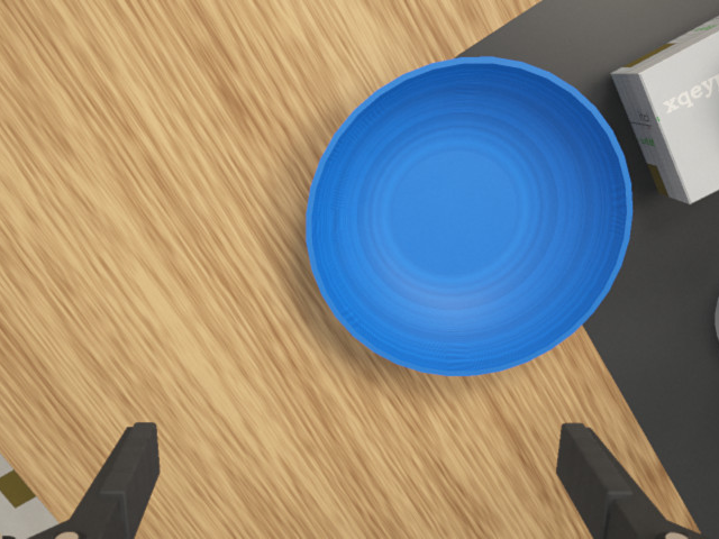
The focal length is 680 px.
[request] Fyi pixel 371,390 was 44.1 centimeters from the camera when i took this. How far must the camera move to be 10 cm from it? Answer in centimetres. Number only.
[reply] 34.1
